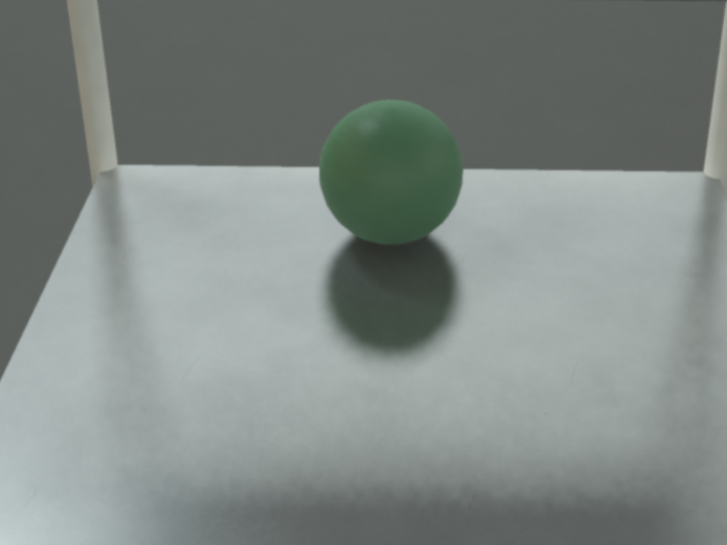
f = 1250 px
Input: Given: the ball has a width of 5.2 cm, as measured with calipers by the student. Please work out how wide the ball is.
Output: 5.2 cm.
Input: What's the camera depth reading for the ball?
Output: ~43.9 cm.
